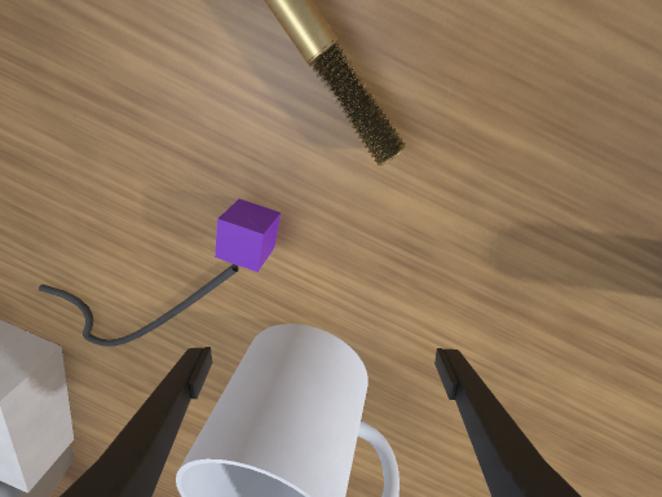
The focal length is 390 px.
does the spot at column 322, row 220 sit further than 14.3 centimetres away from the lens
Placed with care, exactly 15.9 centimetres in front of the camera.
Yes
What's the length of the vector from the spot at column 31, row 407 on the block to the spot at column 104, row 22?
Approx. 24.7 centimetres
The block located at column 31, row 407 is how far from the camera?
Approx. 25.4 centimetres
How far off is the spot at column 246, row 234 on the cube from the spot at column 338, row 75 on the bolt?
Approx. 6.7 centimetres
